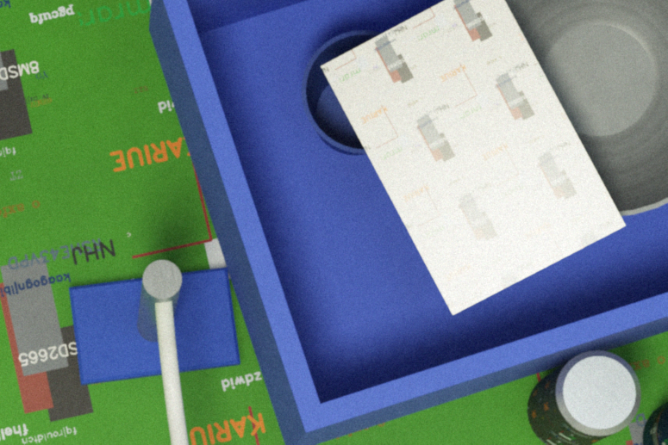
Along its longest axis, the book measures 0.18m.
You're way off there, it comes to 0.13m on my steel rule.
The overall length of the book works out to 0.13m.
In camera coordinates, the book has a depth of 1.4m.
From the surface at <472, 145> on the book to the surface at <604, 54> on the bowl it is 0.1m.
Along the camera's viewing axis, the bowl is 1.45m out.
